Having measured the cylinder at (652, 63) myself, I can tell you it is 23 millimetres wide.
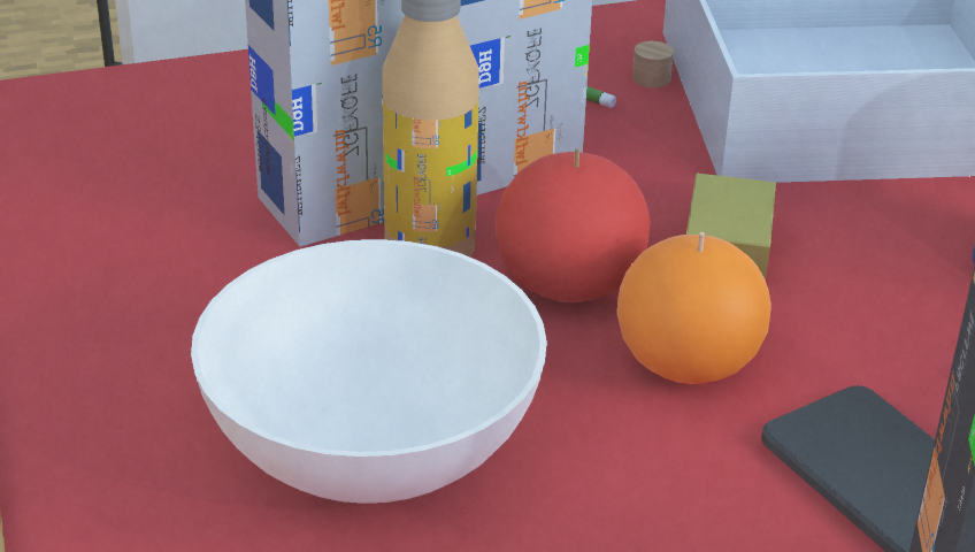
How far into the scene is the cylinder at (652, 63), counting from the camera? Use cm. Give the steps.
Real size ≈ 2.3 cm (from the question)
Endpoints: (634, 62), (672, 66)
Size in the image = sqrt((672 - 634)^2 + (66 - 62)^2) = 38 px
Focal length ≈ 1710 px
Distance from the camera = focal length * real size / size in the image = 1710 * 2.3 / 38 = 103.5 cm
